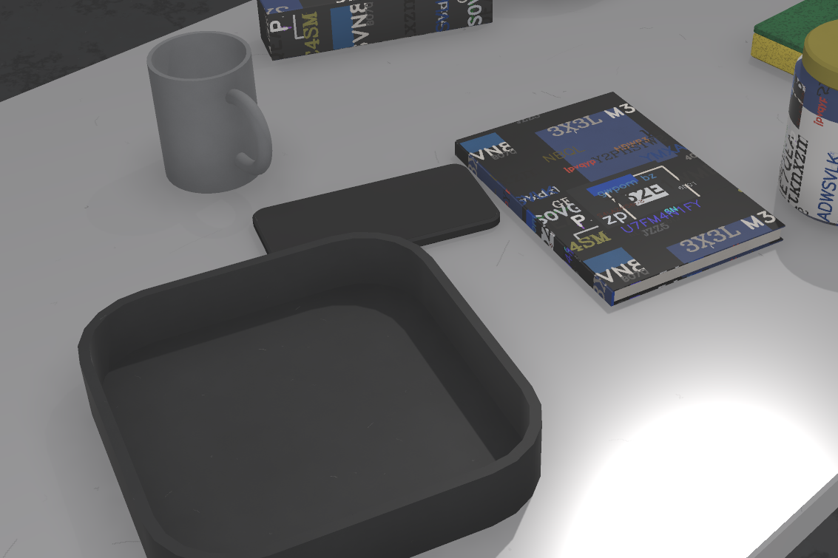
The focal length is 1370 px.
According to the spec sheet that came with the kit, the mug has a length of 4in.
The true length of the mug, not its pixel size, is 4in.
